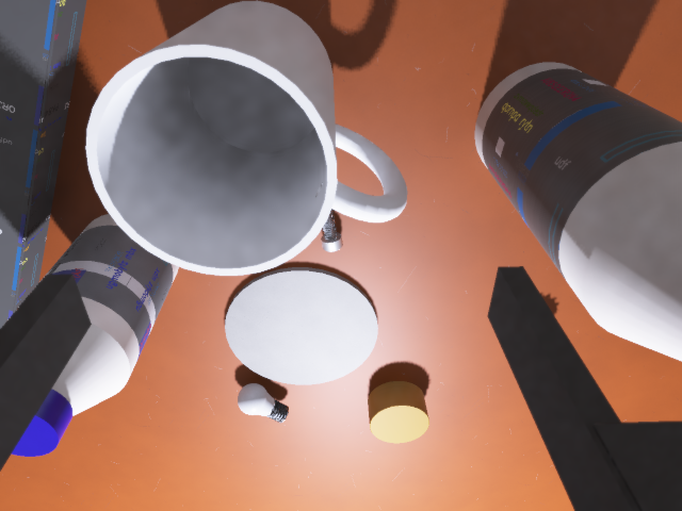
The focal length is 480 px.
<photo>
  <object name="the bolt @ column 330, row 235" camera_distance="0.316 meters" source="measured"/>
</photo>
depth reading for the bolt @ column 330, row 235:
0.316 meters
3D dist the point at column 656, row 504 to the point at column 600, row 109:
0.169 meters
